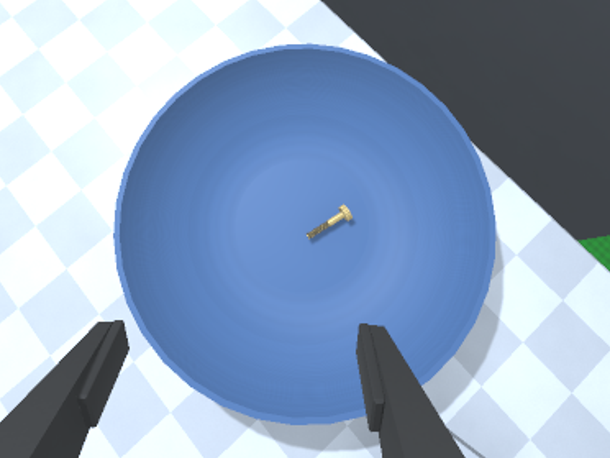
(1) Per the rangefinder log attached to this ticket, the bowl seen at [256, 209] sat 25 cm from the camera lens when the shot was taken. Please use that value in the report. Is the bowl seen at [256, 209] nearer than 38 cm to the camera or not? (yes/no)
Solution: Yes.
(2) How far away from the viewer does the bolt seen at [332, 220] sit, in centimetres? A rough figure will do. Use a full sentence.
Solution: The camera is separated from the bolt seen at [332, 220] by 24 cm.
